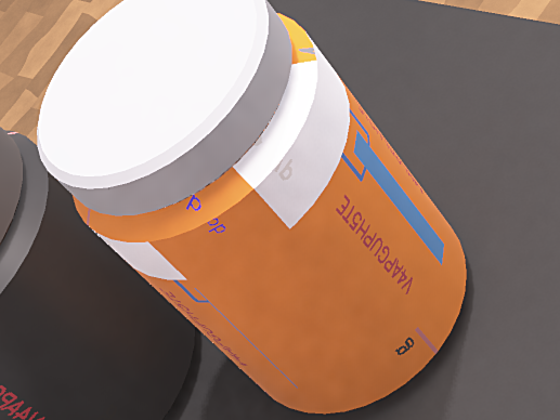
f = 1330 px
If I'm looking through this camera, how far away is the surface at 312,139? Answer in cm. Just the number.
30.9

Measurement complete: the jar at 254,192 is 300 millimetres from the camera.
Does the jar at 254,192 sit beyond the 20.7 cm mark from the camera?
Yes.

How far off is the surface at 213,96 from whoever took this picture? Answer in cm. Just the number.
29.3

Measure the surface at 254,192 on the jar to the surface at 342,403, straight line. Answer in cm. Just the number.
8.4

